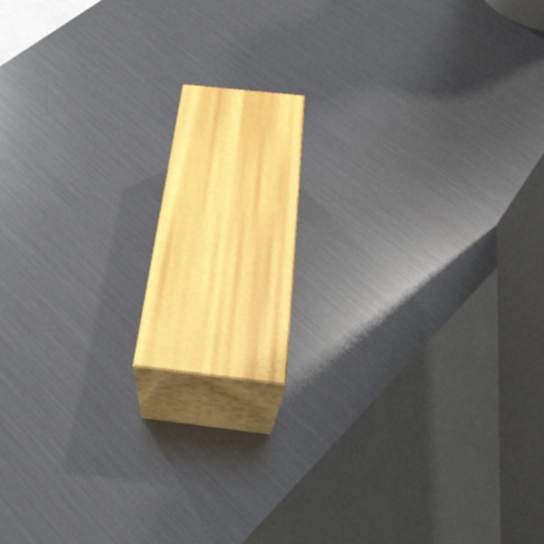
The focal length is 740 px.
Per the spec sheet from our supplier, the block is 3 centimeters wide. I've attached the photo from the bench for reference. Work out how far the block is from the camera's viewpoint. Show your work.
Real size ≈ 3.0 cm (from the question)
Opposite edges: (154, 248), (292, 265)
Apparent size = √((292 - 154)² + (265 - 248)²) = 139 px
Distance from the camera = focal length · real size / apparent size = 740 · 3.0 / 139 = 16.0 cm
